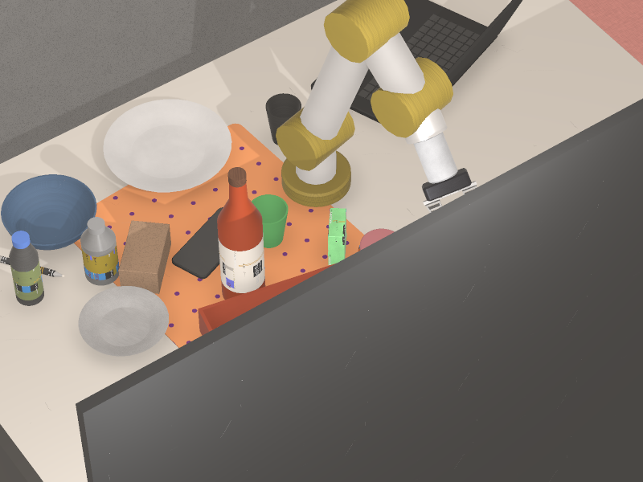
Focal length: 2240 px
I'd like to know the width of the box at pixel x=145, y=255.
0.08 meters.
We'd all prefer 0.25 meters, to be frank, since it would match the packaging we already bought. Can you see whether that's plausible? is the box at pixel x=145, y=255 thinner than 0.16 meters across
Yes.
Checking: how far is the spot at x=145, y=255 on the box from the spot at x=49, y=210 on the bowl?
0.24 meters.
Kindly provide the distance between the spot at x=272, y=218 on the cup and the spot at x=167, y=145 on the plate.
0.28 meters.
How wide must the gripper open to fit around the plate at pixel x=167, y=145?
0.23 meters.
